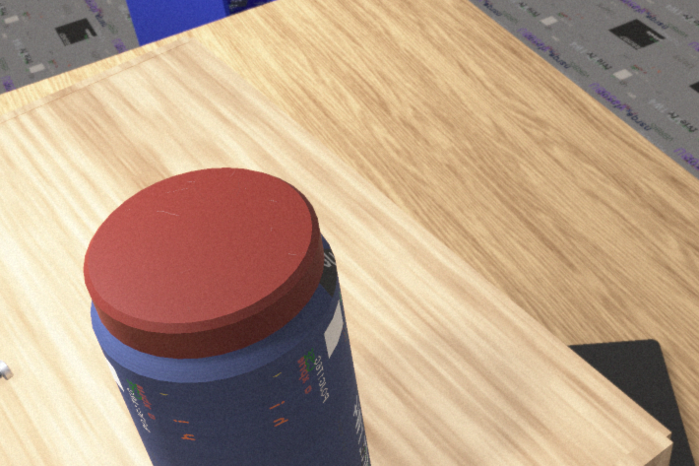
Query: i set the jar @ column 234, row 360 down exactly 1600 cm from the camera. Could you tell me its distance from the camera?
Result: It looks closer to 28.6 cm, so I'd double-check that 1600 cm.
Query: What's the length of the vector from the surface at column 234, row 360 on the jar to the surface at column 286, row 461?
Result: 5.2 cm
